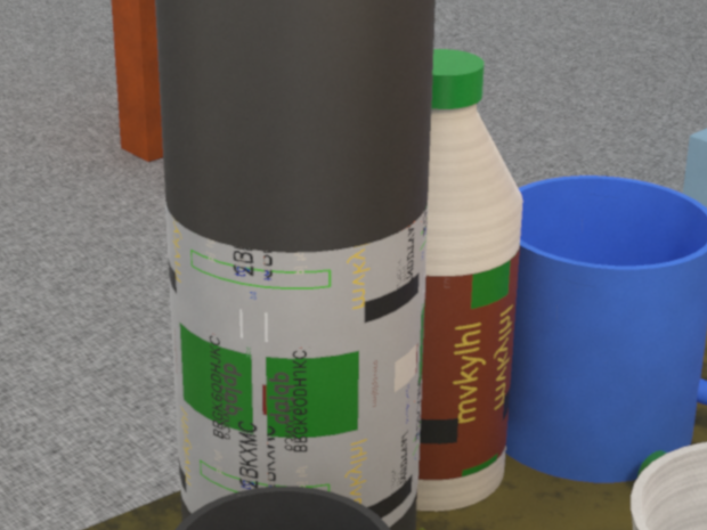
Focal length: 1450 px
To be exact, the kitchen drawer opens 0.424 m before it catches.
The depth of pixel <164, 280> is 2.615 m.
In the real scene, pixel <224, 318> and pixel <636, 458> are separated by 0.221 m, point to point.
